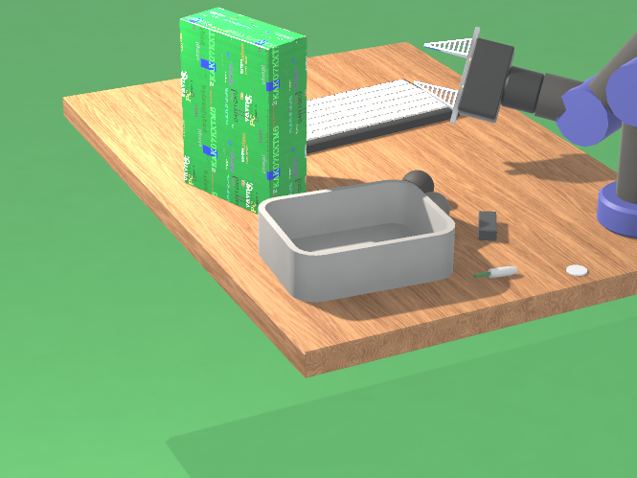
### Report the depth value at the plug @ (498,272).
1.71 m.

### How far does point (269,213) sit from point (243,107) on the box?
0.13 m.

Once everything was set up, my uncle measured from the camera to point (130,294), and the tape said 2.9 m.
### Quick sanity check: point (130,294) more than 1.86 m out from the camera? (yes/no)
Yes.

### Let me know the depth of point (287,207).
1.65 m.

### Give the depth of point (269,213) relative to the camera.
1.64 m.

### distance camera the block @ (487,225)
1.68 m.

